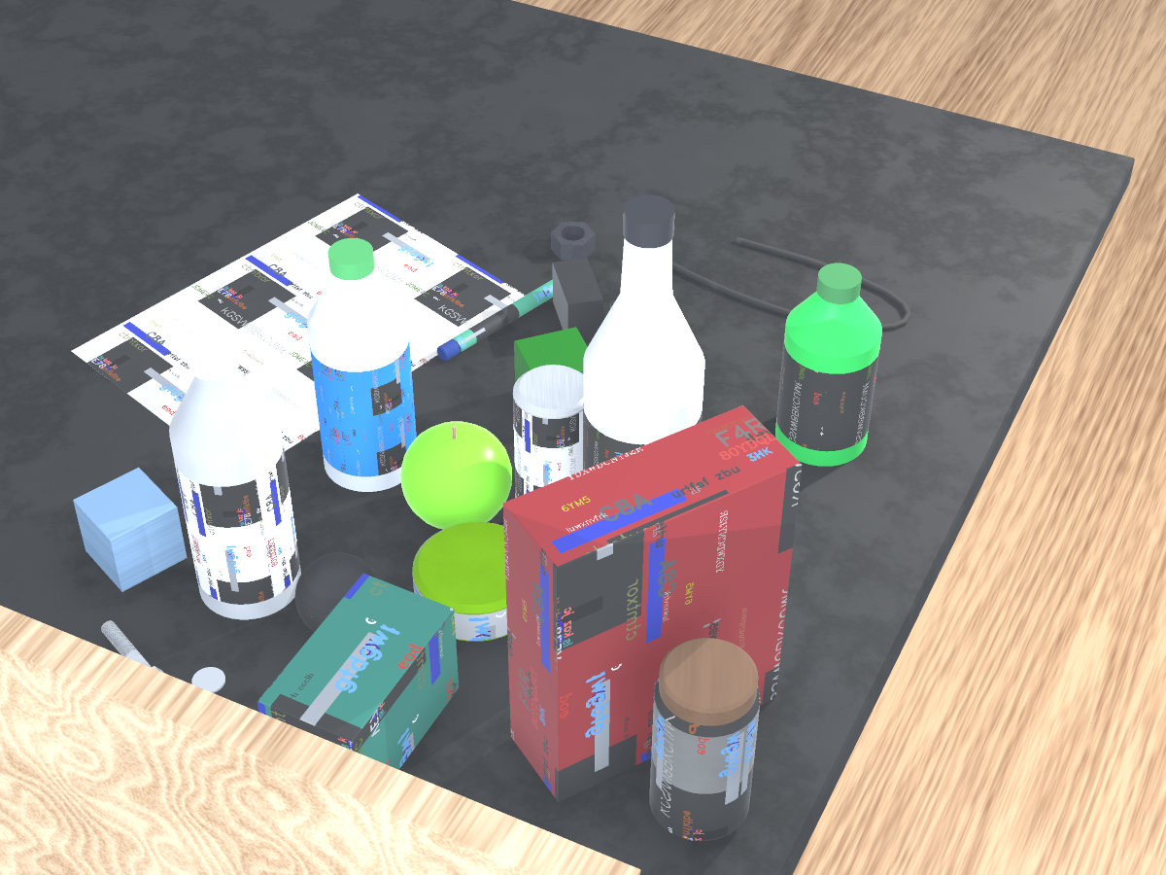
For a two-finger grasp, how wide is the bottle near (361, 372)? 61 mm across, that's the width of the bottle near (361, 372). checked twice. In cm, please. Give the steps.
Physical span ≈ 6.1 cm (as stated)
So the width is 6.1 cm.
